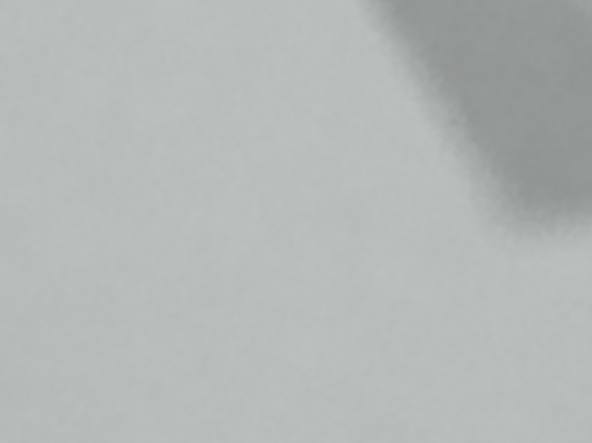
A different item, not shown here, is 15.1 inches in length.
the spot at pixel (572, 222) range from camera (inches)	8.9
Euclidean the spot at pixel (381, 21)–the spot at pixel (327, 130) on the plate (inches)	0.7
